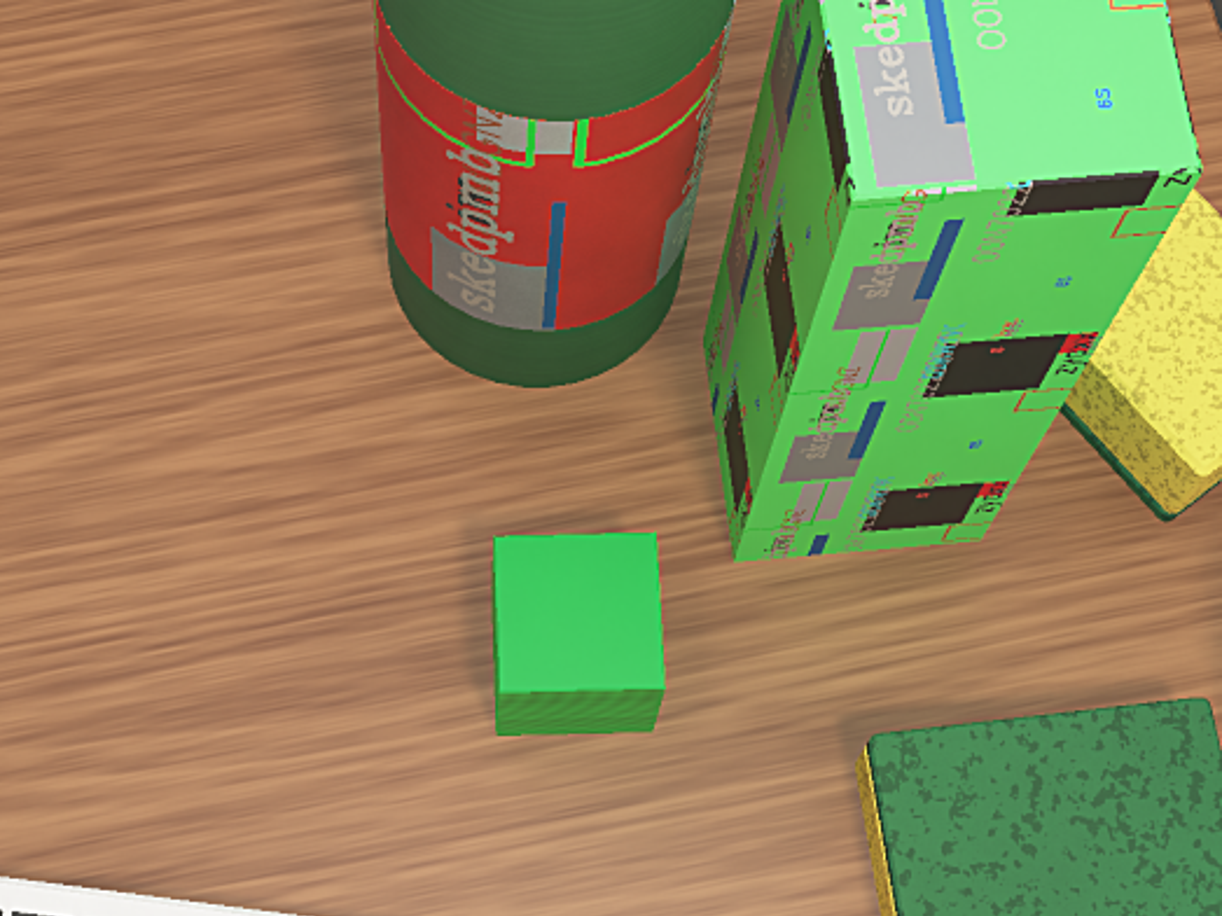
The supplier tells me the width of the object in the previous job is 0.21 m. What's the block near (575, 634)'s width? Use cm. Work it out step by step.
Depth ≈ 63.9 cm
Edge pixels: (495, 636), (660, 631)
Size in the image = sqrt((660 - 495)^2 + (636 - 631)^2) = 165 px
Focal length ≈ 2420 px
True size = depth * size in the image / focal length = 63.9 * 165 / 2420 = 4.4 cm
